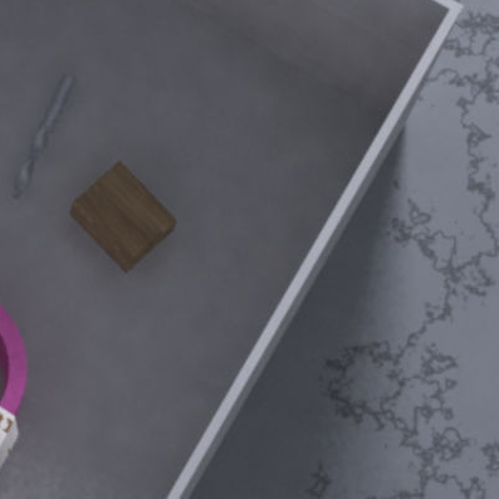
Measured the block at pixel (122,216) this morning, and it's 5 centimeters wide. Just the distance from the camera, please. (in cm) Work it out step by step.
Physical span: about 5.0 cm, as given
Opposite edges: (93, 185), (152, 248)
Span in pixels = sqrt((152 - 93)^2 + (248 - 185)^2) = 86 px
Focal length: about 5000 px
Distance from the camera = focal length * physical span / span in pixels = 5000 * 5.0 / 86 = 290.7 cm
